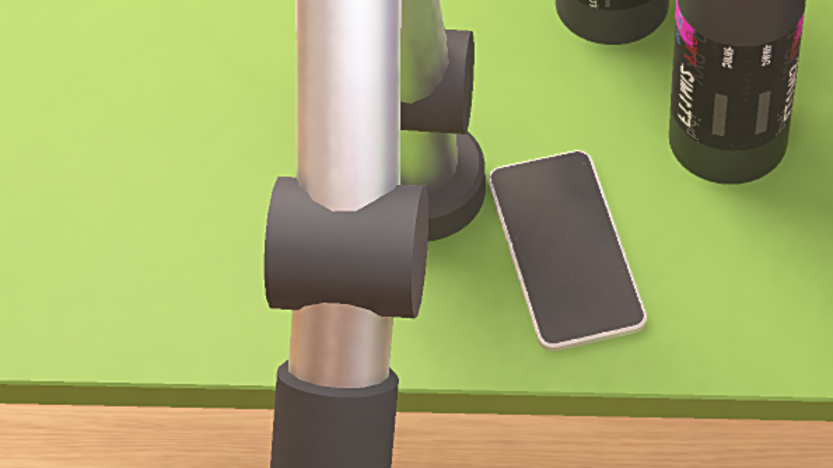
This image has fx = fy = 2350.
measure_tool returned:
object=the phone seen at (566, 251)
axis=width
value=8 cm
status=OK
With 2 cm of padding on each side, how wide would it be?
12 cm.
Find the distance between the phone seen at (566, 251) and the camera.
172 cm.
